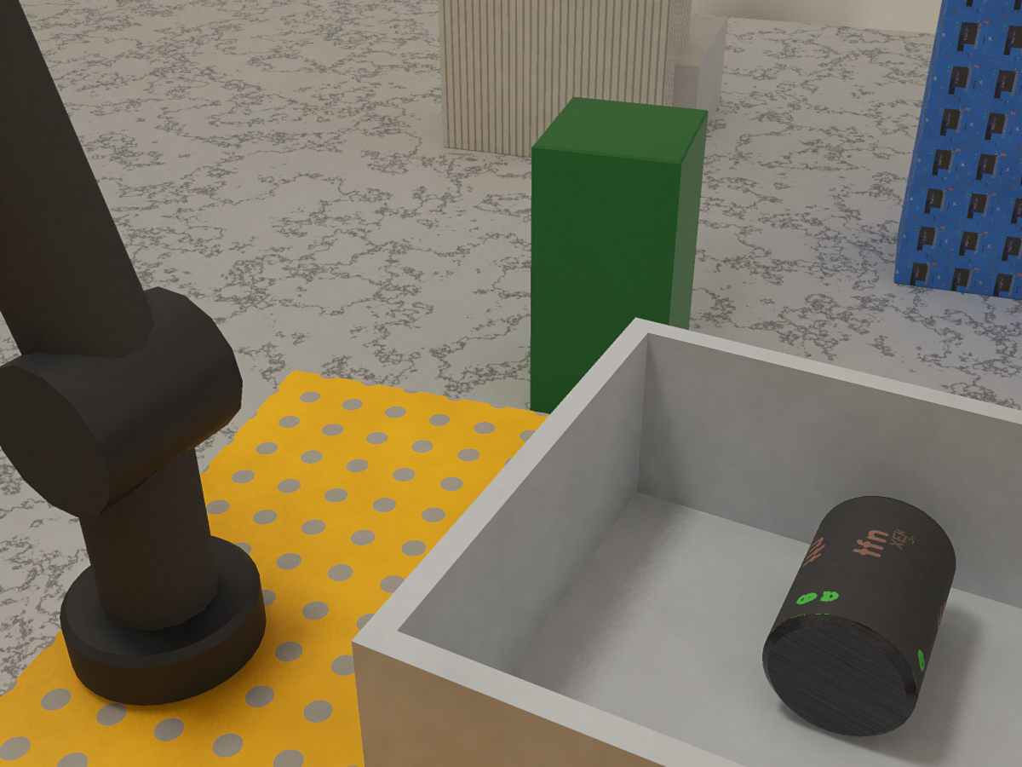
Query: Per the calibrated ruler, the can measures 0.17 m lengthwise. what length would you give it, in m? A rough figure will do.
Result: 0.17 m.
